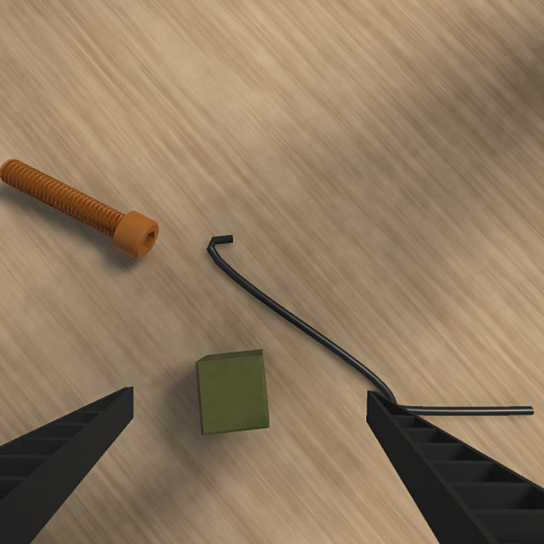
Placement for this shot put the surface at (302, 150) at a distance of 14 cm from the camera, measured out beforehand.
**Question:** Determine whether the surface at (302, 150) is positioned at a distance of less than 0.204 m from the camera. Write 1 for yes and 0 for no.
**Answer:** 1

